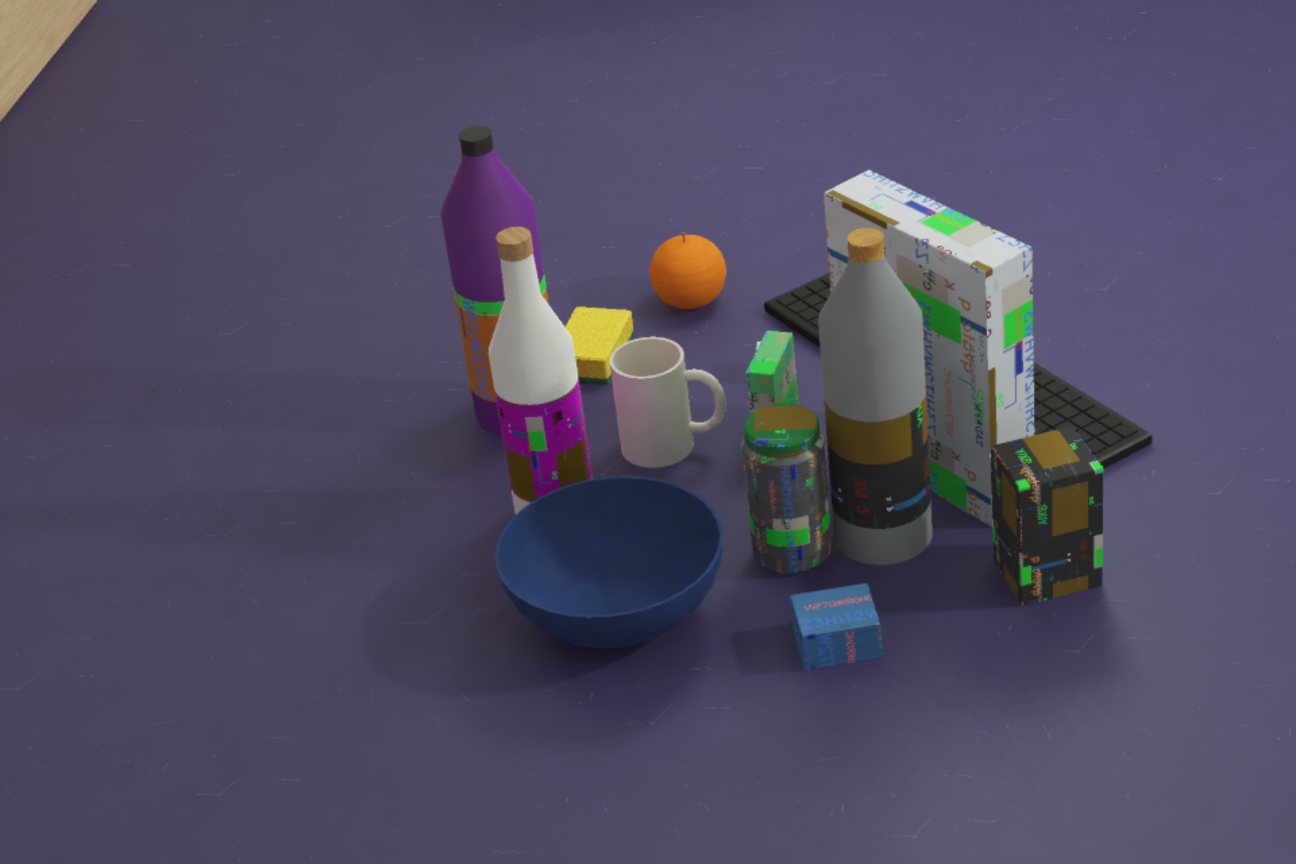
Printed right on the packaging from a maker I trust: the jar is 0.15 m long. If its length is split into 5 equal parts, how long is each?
0.03 m

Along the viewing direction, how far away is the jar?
around 2.06 m

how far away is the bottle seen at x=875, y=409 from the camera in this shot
around 2.03 m

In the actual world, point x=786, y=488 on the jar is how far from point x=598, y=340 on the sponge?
around 0.4 m

